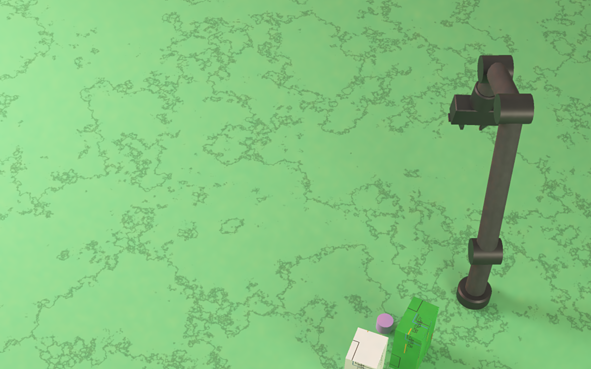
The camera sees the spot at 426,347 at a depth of 219 centimetres.
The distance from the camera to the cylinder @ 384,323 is 224 centimetres.
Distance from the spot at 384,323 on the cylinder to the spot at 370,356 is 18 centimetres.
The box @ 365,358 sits 216 centimetres from the camera.
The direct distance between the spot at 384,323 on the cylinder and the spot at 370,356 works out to 18 centimetres.
